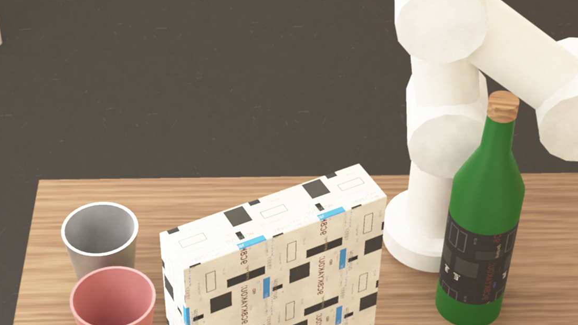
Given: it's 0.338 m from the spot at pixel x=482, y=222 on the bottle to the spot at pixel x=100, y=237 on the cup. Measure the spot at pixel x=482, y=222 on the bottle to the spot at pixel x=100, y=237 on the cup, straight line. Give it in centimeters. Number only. 33.8
